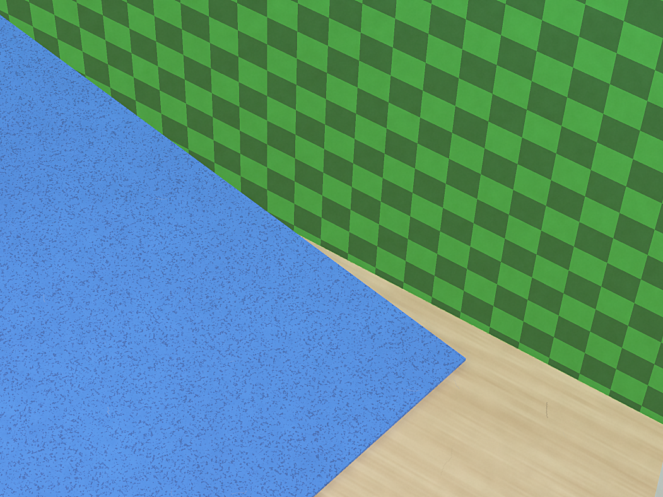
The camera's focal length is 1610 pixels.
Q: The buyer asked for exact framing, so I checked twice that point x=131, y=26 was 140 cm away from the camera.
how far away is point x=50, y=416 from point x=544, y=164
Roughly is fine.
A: It comes to 52 cm.
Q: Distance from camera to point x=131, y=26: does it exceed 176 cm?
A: No.
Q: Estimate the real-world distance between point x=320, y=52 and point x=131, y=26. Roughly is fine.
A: I get 21 cm.
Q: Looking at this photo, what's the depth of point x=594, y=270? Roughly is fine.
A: The camera is 126 cm from point x=594, y=270.
